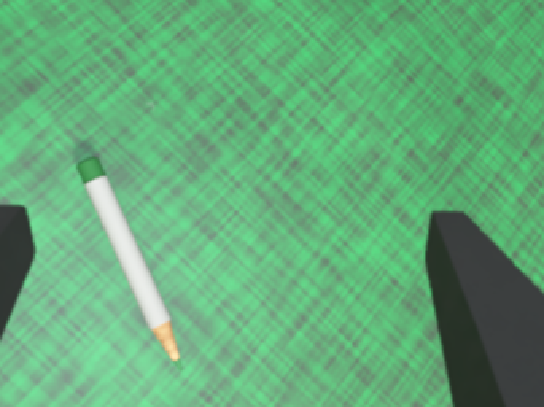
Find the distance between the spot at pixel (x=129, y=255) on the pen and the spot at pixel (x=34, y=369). Approx. 54 mm.
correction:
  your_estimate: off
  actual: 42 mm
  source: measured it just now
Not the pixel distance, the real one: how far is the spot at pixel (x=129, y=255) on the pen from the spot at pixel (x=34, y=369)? 42 mm.
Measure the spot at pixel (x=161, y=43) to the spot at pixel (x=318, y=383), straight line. Approx. 127 mm.
